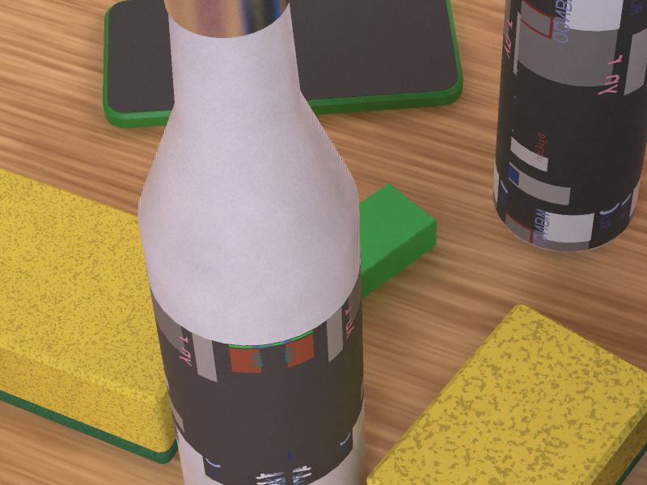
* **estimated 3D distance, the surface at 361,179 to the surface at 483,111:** 60 mm
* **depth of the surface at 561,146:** 581 mm
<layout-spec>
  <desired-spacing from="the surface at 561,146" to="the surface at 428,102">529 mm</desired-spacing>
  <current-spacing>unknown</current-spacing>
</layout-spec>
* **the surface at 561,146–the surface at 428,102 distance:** 103 mm
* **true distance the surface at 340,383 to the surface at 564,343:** 98 mm
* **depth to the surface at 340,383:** 496 mm
